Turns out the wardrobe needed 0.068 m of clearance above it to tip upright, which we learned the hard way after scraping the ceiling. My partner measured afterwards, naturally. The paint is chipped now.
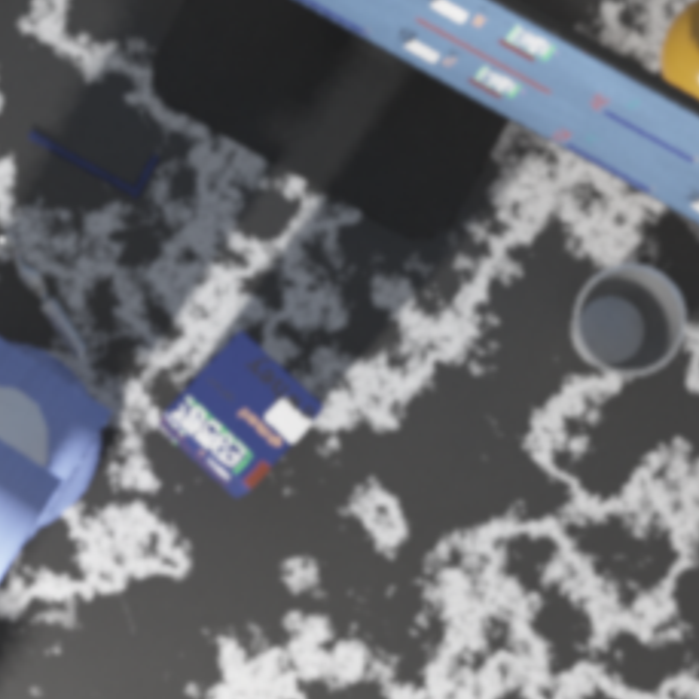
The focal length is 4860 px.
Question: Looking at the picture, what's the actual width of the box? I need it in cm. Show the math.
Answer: Distance ≈ 291.5 cm
Endpoints: (197, 376), (283, 454)
Size in pixels = √((283 - 197)² + (454 - 376)²) = 116 px
Physical size = distance · size in pixels / focal length = 291.5 · 116 / 4860 = 7.0 cm
